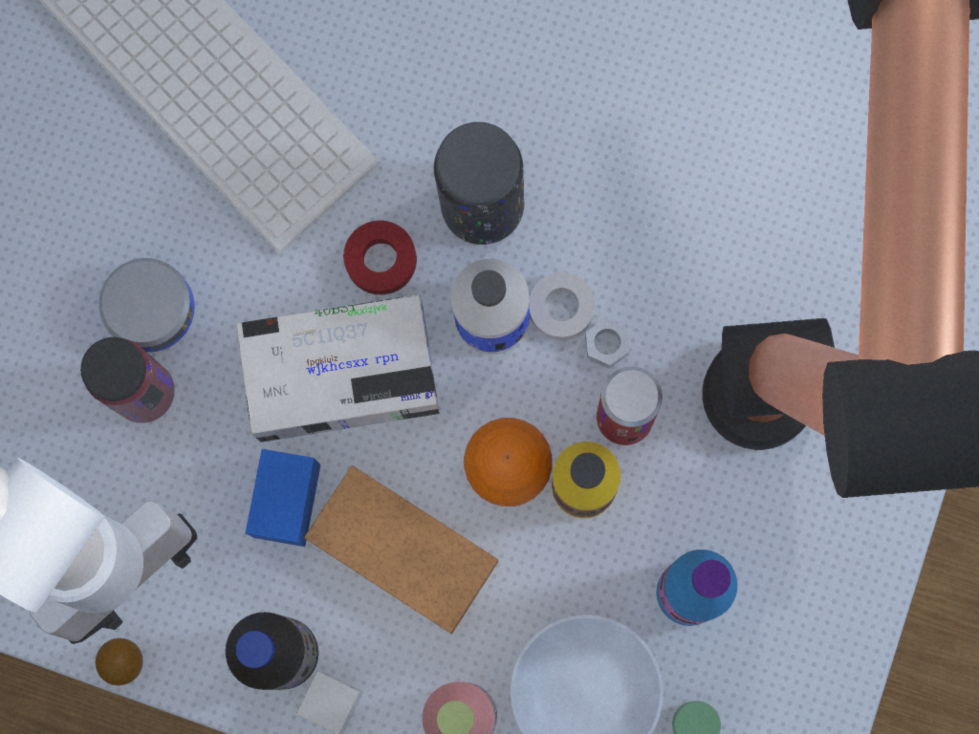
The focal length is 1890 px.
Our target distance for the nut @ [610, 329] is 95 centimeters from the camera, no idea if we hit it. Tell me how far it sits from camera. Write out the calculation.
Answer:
True size ≈ 4.3 cm
Opposite edges: (585, 333), (628, 353)
Size in pixels = √((628 − 585)² + (353 − 333)²) = 47 px
Depth = focal length × true size ÷ size in pixels = 1890 × 4.3 ÷ 47 = 172.9 cm
